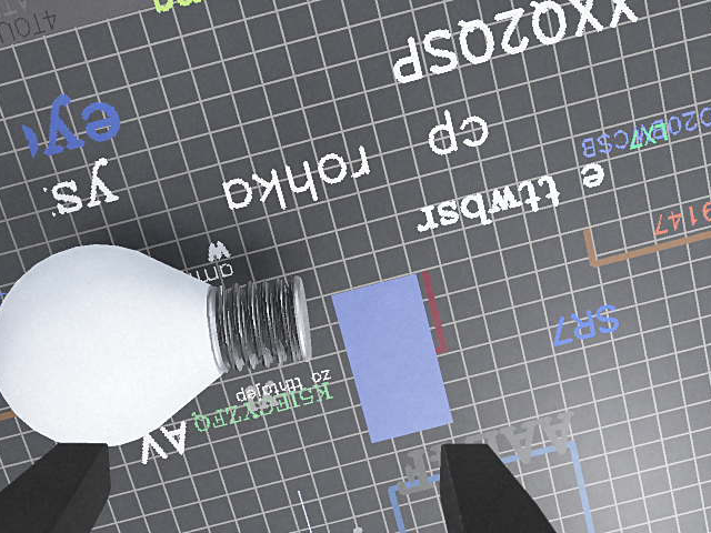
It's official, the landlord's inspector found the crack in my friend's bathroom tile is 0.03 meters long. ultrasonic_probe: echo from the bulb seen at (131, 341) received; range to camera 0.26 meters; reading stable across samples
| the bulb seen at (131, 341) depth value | 0.26 meters. |
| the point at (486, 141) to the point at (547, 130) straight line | 0.02 meters. |
